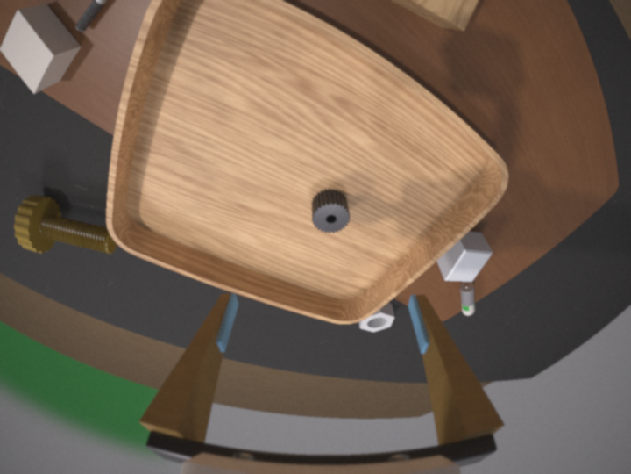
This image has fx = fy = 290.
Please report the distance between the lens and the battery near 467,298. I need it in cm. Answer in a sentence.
The battery near 467,298 has a depth from the camera of 25.8 cm.
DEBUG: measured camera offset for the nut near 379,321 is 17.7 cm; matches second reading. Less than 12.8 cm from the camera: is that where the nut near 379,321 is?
Nope
